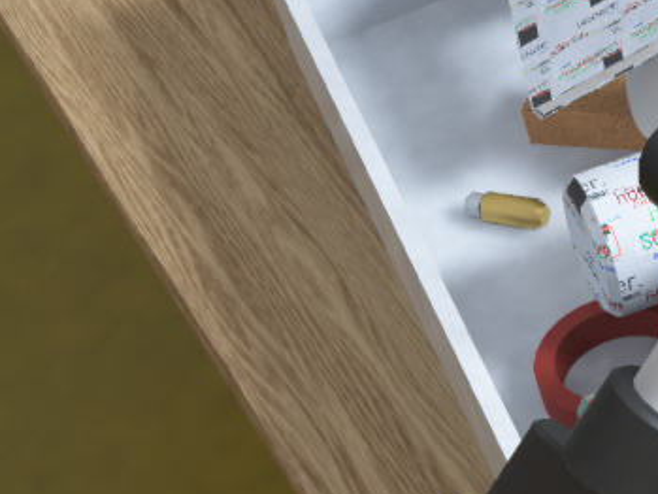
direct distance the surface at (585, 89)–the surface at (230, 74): 0.4m.
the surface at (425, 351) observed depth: 2.1m.
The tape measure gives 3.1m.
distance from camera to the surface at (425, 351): 3.1m.
